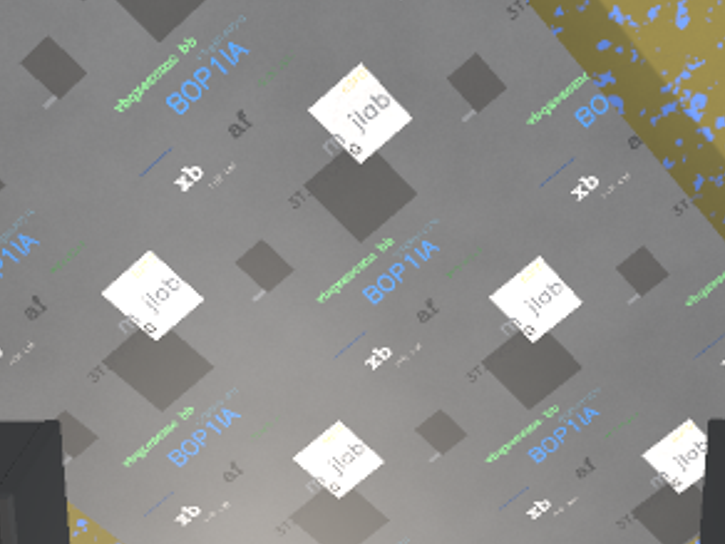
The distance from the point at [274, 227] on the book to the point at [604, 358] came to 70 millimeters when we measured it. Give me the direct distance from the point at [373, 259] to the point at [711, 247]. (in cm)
6.4
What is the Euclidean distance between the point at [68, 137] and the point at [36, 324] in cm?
3.6
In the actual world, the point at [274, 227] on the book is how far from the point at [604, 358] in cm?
7
